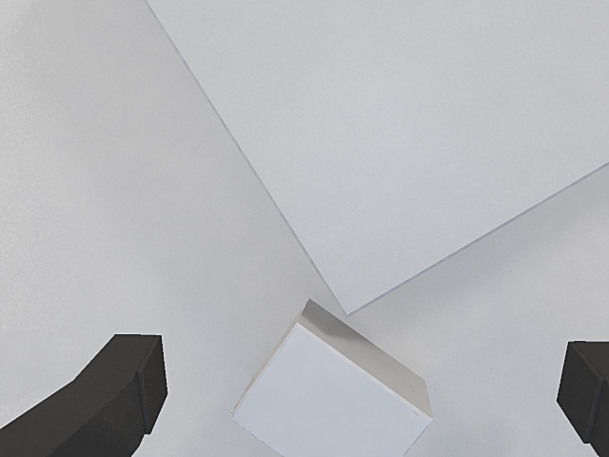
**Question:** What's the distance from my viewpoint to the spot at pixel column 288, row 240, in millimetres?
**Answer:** 142

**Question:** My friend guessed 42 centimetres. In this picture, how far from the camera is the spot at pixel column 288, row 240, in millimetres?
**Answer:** 142

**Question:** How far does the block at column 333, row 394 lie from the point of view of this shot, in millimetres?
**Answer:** 121

